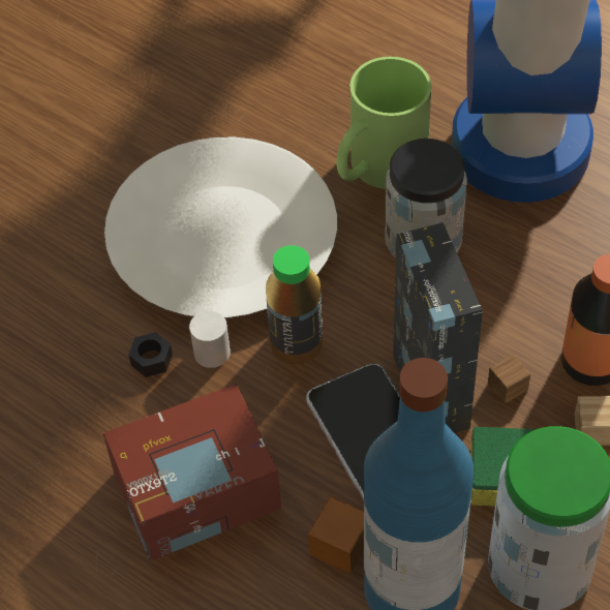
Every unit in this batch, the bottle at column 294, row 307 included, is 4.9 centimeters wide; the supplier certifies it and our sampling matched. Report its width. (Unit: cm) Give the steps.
Physical span = 4.9 cm (as stated)
So the width is 4.9 cm.
